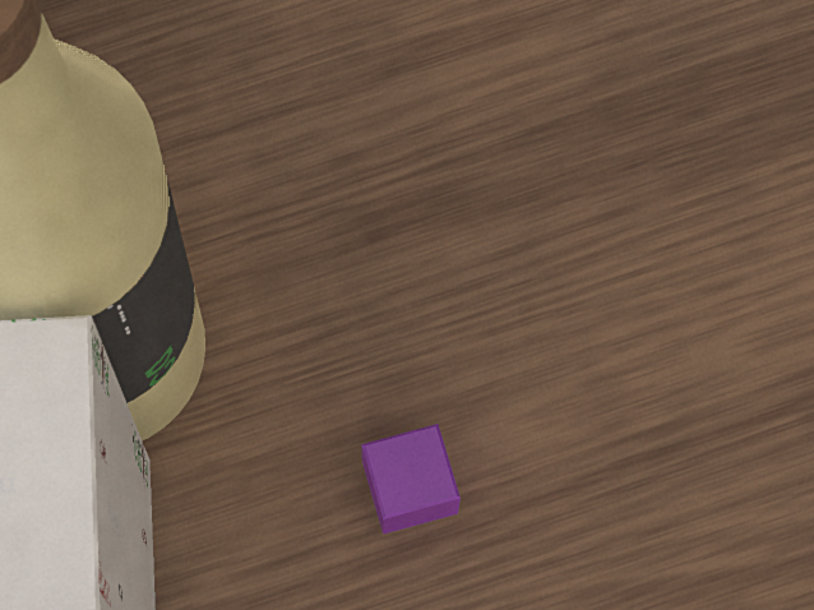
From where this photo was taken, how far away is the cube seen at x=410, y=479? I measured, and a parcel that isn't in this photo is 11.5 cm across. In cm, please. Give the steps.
Physical span ≈ 2.2 cm
Edges: (370, 490), (451, 467)
Span in pixels = √((451 − 370)² + (490 − 467)²) = 84 px
Focal length ≈ 2320 px
Distance = focal length × physical span ÷ span in pixels = 2320 × 2.2 ÷ 84 = 60.8 cm
